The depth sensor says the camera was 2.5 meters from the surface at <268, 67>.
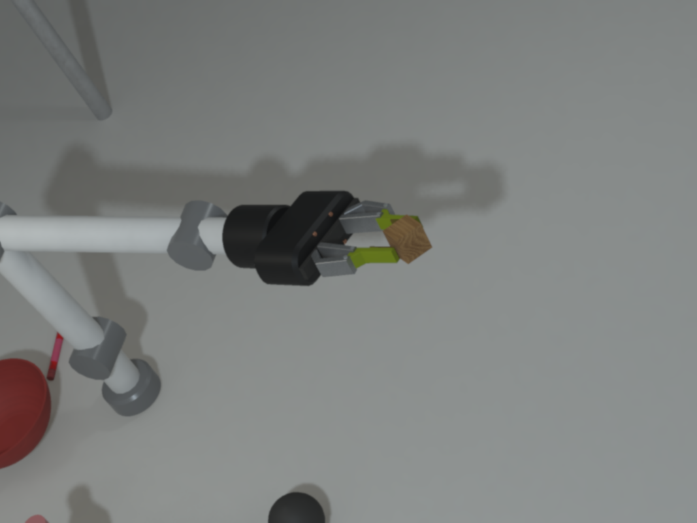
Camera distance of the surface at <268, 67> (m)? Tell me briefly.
2.5 meters.
